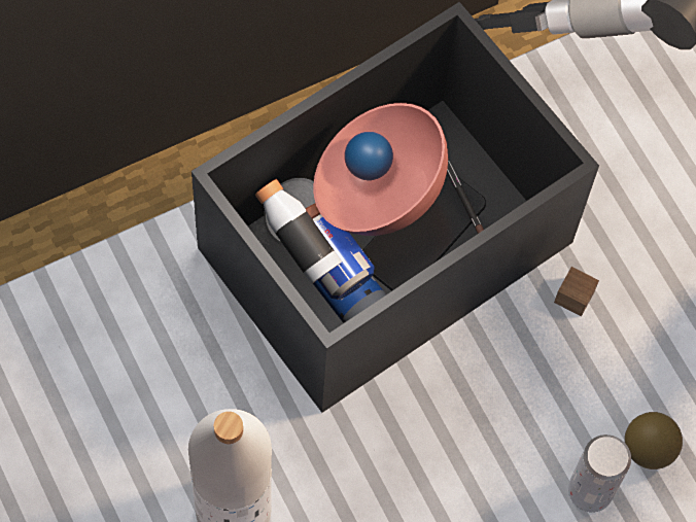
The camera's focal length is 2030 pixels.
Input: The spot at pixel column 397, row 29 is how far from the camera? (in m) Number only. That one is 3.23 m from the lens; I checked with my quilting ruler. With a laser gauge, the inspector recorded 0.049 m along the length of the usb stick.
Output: 3.23
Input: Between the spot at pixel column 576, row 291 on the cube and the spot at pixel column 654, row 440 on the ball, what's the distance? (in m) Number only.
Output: 0.21
